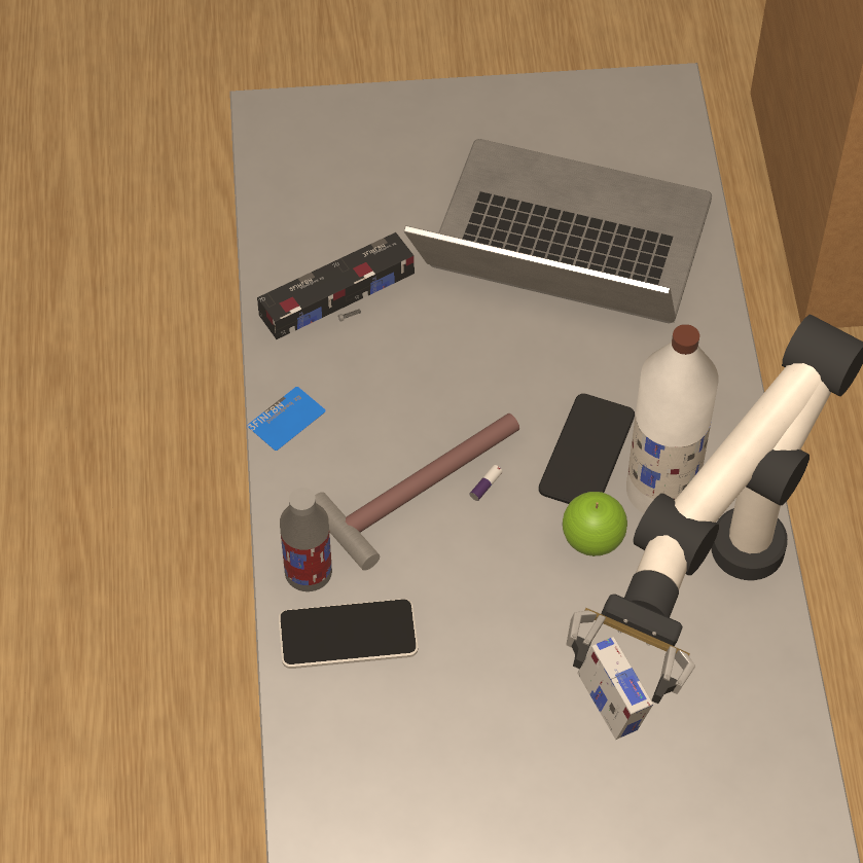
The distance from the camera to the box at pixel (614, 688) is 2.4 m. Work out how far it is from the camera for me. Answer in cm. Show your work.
Depth ≈ 240.0 cm (as stated)
So the depth is 240.0 cm.
